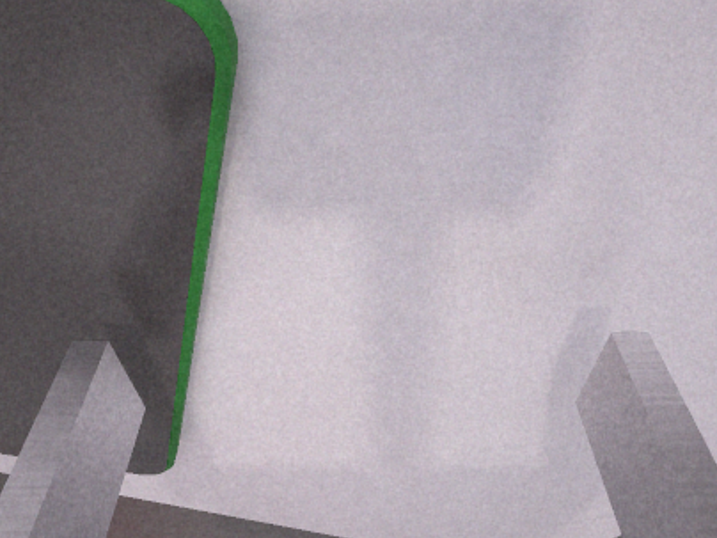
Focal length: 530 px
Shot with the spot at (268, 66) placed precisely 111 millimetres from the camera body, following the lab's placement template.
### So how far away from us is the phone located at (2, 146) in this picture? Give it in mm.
111 millimetres

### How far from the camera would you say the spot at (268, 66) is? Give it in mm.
111 millimetres

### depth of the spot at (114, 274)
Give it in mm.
135 millimetres

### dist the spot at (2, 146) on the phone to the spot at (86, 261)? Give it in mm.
33 millimetres

